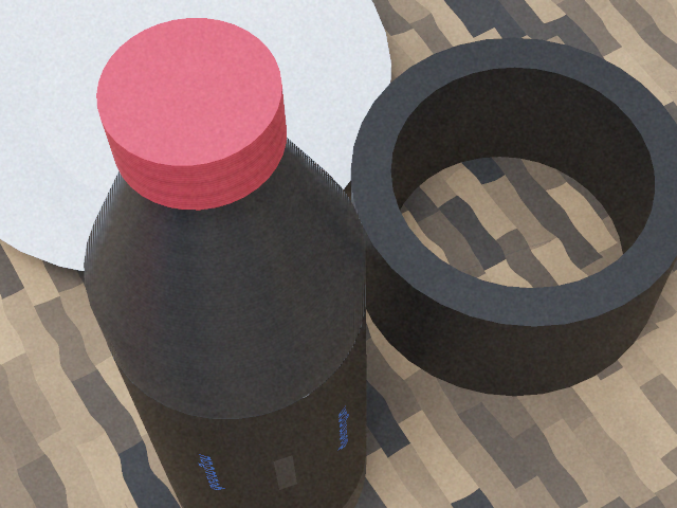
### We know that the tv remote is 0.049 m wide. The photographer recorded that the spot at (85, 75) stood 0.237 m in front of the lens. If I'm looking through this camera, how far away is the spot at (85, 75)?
From what you told me, 0.237 m.

